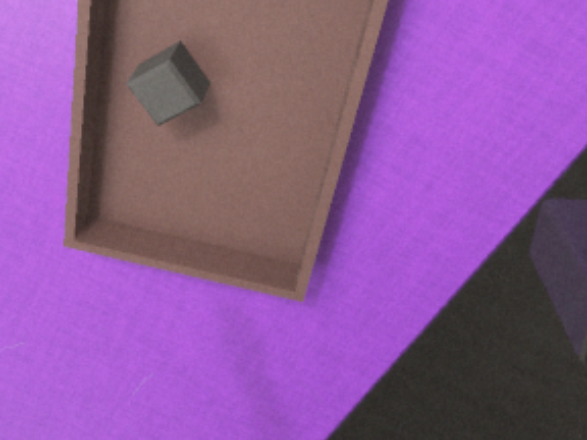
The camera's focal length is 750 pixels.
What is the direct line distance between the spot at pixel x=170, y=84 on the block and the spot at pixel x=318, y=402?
Roughly 7 in.

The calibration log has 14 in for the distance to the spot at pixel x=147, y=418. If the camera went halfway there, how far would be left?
7 in.

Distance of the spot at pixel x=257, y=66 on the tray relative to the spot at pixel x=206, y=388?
Roughly 6 in.

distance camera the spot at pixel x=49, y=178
Roughly 11 in.

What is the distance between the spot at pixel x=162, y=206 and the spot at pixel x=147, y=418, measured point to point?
Roughly 5 in.

